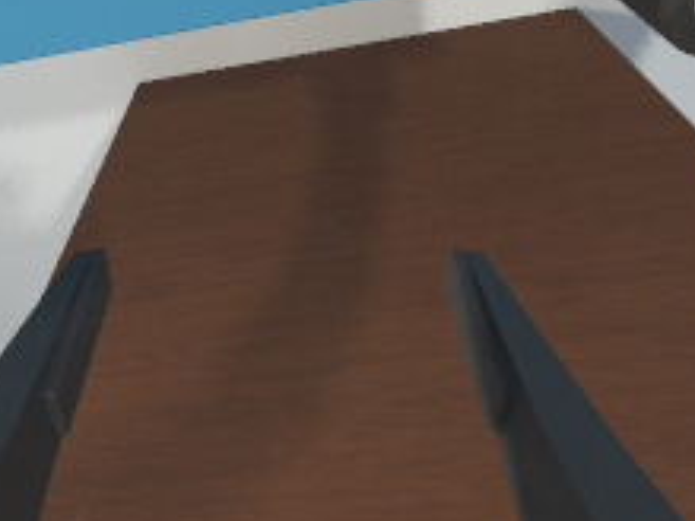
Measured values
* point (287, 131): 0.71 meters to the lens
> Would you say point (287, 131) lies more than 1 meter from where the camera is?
No
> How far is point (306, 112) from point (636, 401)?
Roughly 0.463 meters
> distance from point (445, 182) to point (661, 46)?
Roughly 0.508 meters
